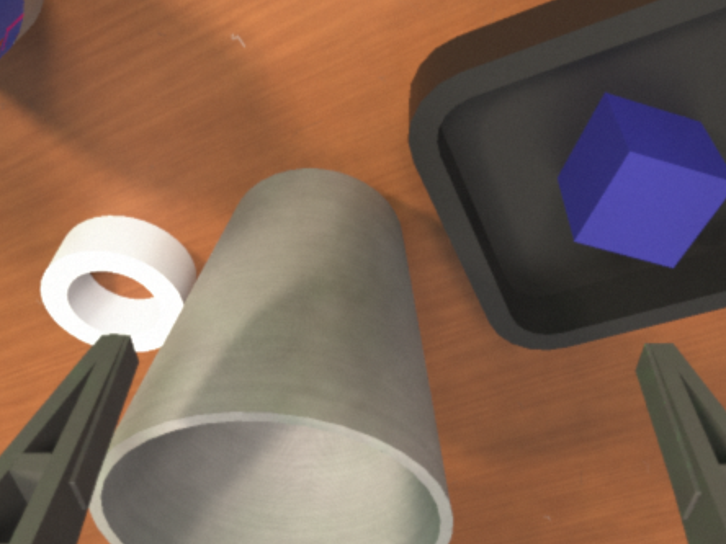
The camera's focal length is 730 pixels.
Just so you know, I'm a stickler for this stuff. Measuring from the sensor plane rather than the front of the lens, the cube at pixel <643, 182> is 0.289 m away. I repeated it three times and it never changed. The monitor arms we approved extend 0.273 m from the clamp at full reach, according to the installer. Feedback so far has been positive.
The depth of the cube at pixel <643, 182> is 0.289 m.
